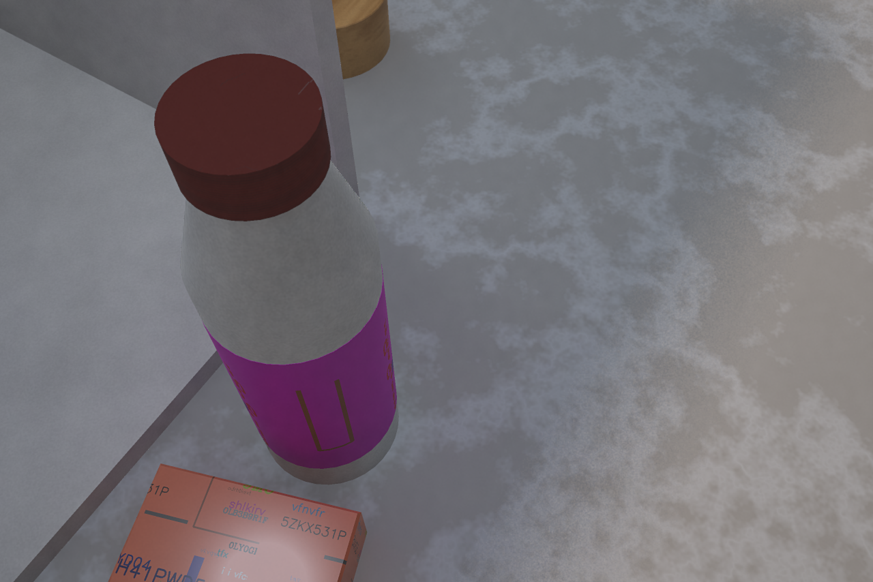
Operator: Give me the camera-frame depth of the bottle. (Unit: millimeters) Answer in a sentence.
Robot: The range from the camera to the bottle is 156mm.
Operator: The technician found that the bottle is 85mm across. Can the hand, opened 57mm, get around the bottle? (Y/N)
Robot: N
